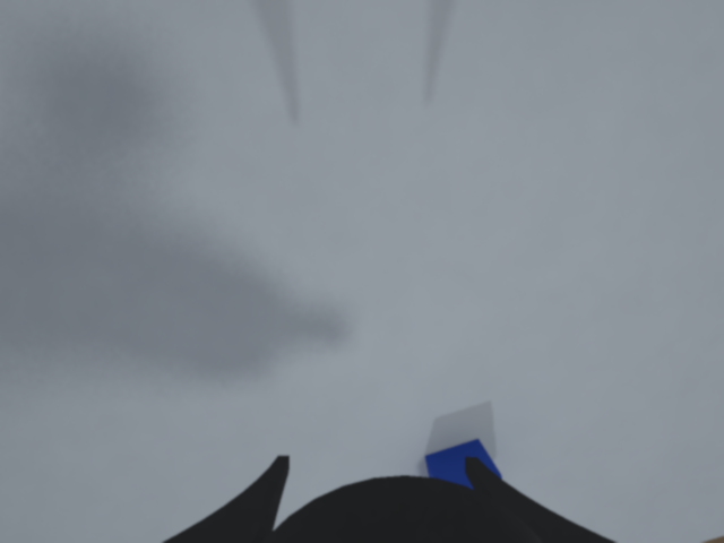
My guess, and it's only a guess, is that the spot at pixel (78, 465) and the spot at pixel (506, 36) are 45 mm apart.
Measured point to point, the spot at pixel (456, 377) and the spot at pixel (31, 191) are 262 mm apart.
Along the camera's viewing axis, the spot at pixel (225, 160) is 193 mm out.
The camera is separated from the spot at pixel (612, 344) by 283 mm.
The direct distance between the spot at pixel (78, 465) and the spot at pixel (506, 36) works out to 346 mm.
